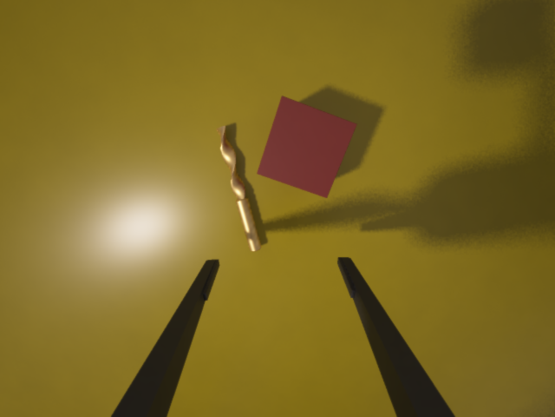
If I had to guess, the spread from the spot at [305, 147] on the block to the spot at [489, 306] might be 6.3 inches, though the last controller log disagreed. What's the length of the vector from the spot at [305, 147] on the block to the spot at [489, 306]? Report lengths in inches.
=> 8.6 inches
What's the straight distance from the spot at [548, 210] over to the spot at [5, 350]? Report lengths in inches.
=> 19.2 inches
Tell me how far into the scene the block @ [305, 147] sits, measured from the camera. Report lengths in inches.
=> 4.7 inches
